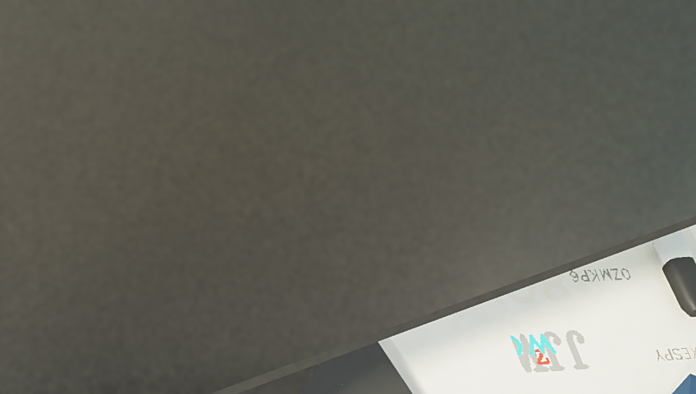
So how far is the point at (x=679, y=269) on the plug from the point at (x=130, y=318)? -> 46.1 cm
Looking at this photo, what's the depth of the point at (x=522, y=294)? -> 111.5 cm
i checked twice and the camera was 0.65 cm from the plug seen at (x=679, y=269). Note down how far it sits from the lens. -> I think there's been a mix-up: it looks like 115.2 cm, not 0.65 cm.
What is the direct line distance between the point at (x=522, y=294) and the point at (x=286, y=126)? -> 42.8 cm
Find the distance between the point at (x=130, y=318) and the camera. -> 76.4 cm
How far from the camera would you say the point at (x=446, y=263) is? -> 90 cm
